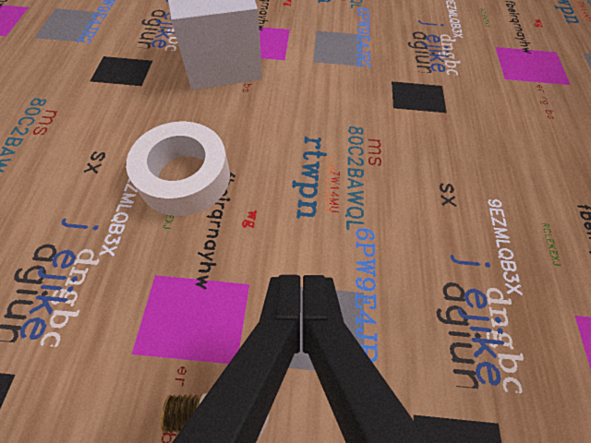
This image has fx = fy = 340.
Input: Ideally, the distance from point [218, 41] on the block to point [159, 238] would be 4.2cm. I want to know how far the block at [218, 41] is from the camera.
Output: 21.7cm.
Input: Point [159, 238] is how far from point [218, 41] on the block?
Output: 13cm.
